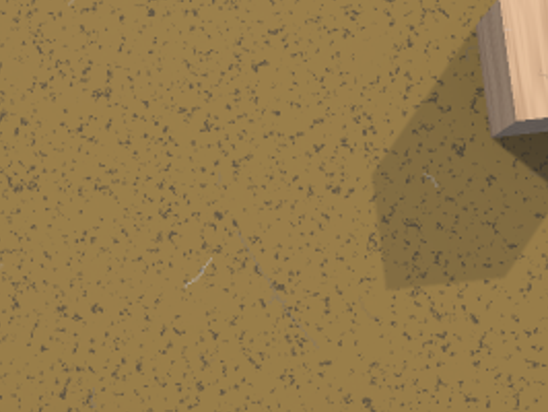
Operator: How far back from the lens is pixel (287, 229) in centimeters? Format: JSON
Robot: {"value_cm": 19.9}
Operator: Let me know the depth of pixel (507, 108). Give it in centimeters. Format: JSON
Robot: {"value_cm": 18.7}
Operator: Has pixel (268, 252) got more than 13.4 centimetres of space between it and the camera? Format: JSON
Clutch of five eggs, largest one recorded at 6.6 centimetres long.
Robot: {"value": true}
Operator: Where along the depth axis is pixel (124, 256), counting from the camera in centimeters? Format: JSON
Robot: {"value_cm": 19.8}
